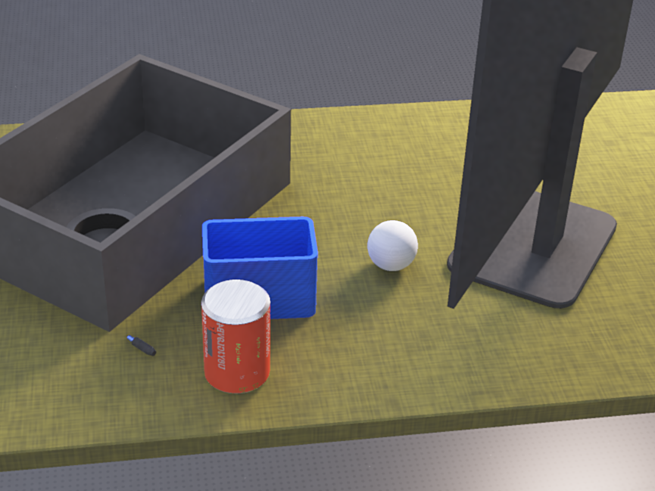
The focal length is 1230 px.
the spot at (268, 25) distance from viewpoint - 343 centimetres.
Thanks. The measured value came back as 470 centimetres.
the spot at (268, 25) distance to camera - 470 centimetres.
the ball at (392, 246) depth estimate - 207 centimetres.
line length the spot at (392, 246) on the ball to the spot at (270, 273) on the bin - 23 centimetres.
